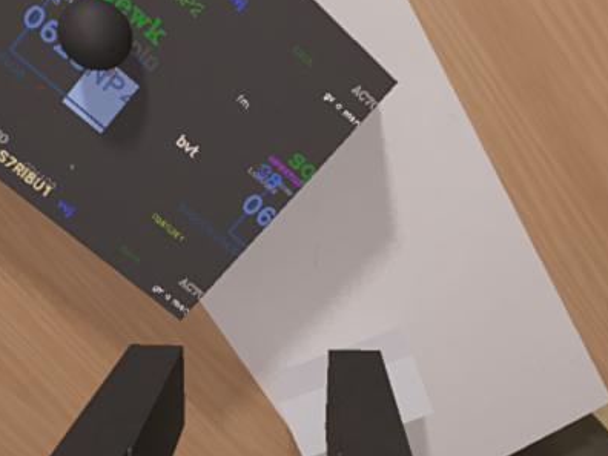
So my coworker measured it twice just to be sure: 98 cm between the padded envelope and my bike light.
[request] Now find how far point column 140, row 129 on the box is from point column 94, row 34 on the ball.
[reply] 4.9 cm.
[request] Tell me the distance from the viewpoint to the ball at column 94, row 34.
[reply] 20.8 cm.
